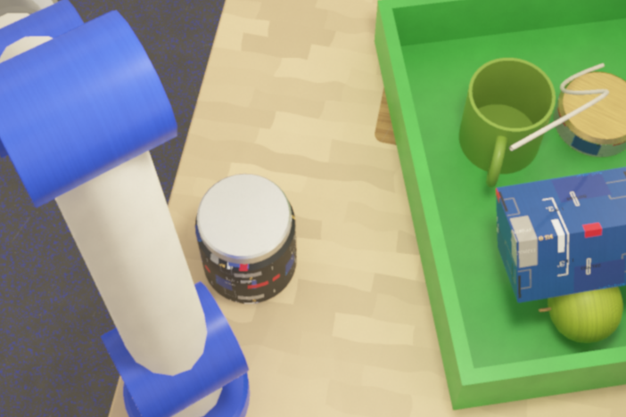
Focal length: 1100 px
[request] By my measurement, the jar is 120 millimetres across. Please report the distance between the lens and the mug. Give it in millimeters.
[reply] 1571 millimetres
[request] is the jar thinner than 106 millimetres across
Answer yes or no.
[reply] no
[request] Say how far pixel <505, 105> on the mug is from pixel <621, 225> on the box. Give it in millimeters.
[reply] 340 millimetres
